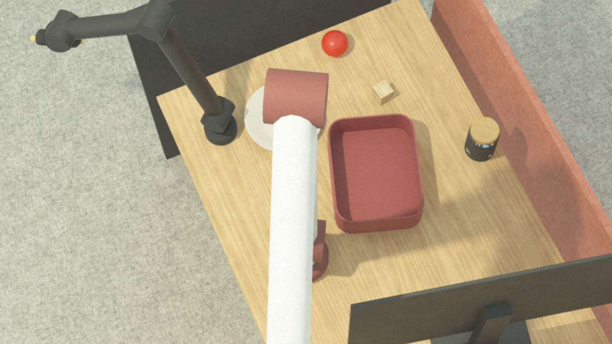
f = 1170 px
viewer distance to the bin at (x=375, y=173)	2.77 metres.
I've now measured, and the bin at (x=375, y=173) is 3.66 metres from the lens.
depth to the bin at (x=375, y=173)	3.66 metres.
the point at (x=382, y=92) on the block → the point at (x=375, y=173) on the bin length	0.26 metres.
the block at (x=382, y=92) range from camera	3.71 metres.
